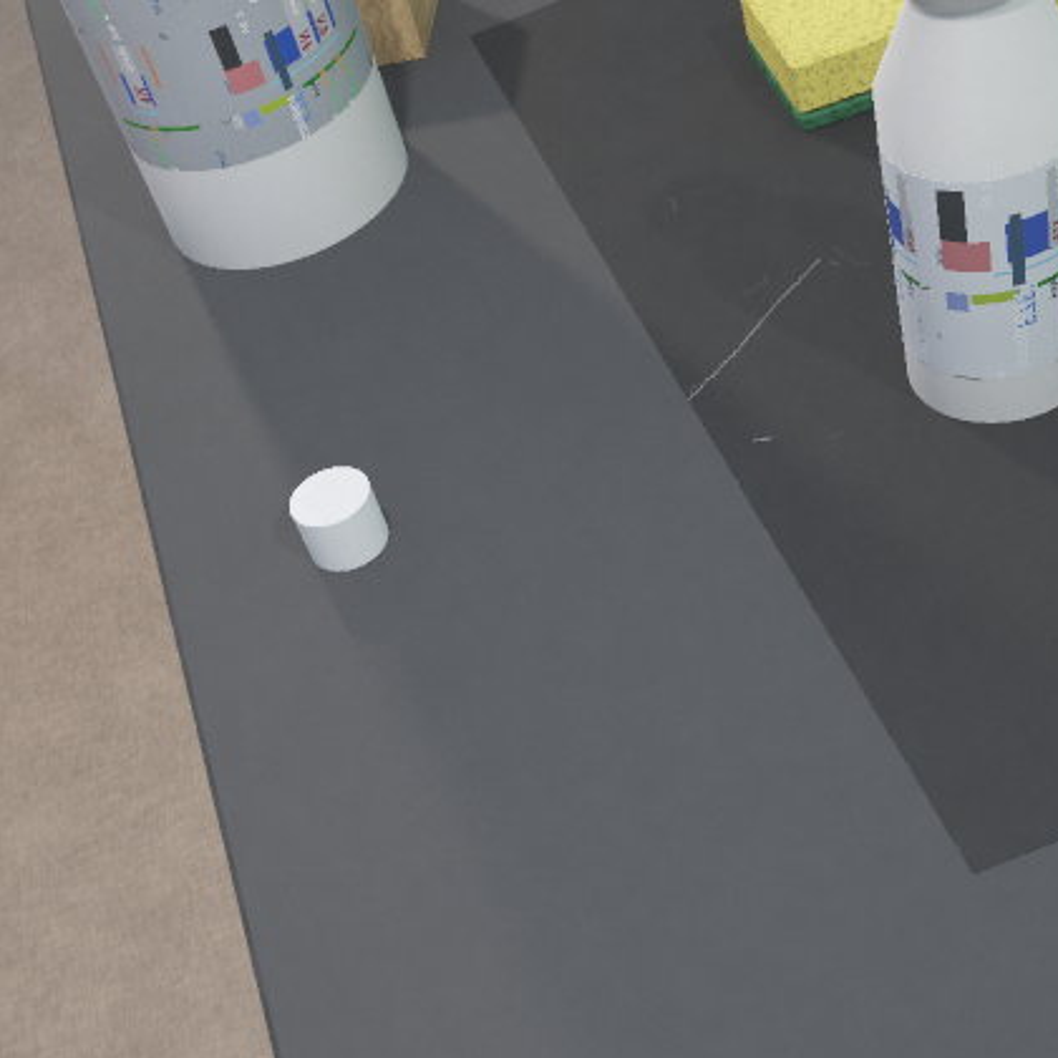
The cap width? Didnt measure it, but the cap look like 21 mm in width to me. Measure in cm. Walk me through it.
Depth ≈ 49.1 cm
Edges: (303, 534), (377, 503)
Span in the image = sqrt((377 - 303)^2 + (534 - 503)^2) = 80 px
Focal length ≈ 1820 px
Real span = depth * span in the image / focal length = 49.1 * 80 / 1820 = 2.2 cm
